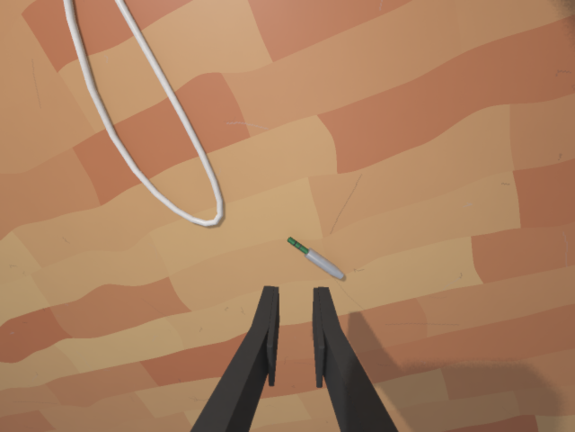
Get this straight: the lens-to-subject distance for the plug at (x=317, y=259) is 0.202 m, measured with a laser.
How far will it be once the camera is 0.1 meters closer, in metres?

0.102 meters

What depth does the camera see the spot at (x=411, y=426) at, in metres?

0.266 meters

